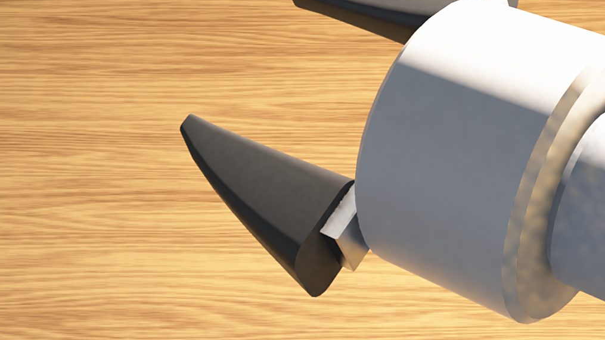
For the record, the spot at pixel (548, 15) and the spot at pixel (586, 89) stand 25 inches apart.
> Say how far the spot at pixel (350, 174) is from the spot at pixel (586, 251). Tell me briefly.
Straight line: 20.9 inches.
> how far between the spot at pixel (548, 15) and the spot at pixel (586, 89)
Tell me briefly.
25 inches
